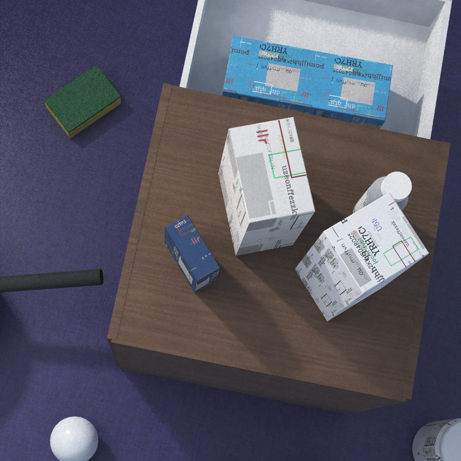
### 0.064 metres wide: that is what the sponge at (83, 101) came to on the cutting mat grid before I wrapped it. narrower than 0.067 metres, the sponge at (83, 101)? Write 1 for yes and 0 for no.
1

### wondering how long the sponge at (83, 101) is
approximately 0.094 metres

